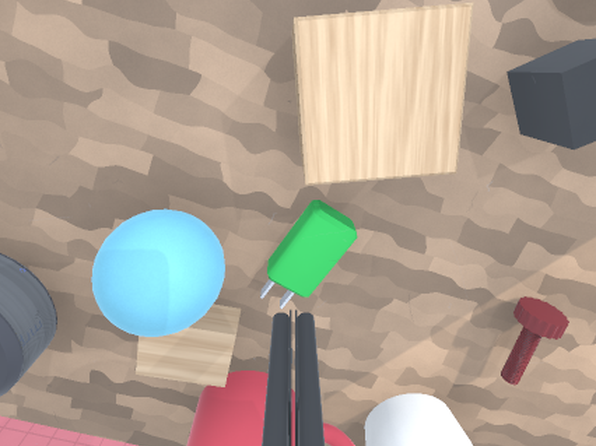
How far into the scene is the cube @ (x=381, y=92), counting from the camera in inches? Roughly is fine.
4 inches or so.

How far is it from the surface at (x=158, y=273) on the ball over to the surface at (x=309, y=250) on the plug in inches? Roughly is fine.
~3 inches

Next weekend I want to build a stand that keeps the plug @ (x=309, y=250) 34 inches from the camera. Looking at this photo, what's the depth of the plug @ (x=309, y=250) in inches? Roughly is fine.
Around 6 inches.

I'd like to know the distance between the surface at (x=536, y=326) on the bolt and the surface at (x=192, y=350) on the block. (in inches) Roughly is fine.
Estimated: 7 inches.

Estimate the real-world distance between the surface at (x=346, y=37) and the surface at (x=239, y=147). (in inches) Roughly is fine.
Around 3 inches.

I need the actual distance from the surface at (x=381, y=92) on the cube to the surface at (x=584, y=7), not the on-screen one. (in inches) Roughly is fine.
The distance is about 5 inches.

